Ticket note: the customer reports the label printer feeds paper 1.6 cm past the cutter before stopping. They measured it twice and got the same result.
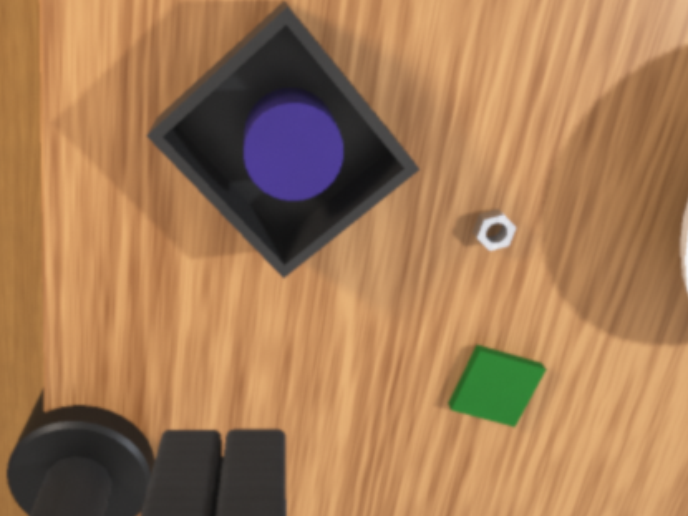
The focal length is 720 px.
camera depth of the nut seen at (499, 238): 42 cm.
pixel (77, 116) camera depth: 37.2 cm.
